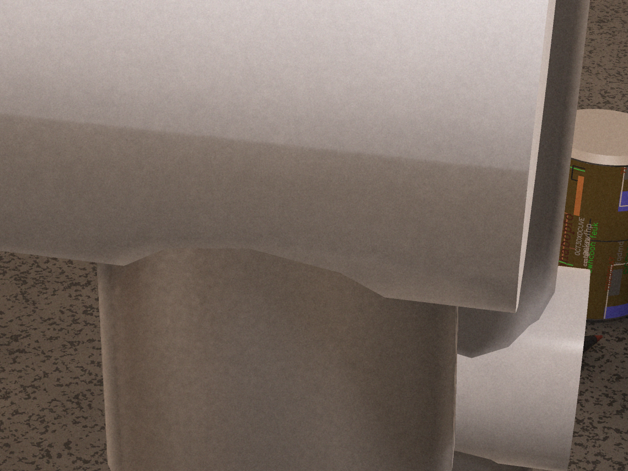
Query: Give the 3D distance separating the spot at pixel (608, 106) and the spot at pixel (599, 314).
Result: About 334 mm
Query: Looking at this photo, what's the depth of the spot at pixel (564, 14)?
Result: About 529 mm
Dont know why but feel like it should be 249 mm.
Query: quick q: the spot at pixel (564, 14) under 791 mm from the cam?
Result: Yes
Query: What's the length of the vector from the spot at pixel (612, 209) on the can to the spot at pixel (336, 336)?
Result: About 779 mm
